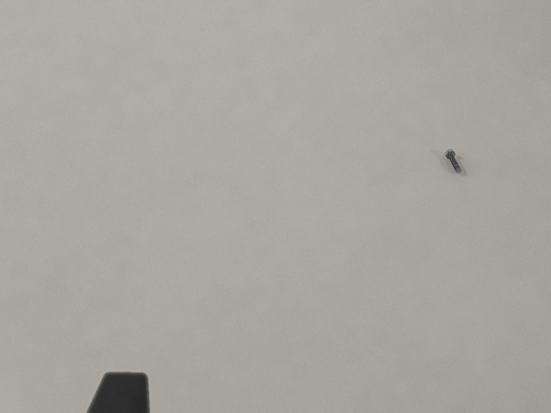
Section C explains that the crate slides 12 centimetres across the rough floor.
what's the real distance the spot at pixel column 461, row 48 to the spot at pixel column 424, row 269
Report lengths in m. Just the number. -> 0.194
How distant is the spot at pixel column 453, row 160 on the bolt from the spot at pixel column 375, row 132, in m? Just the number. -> 0.051
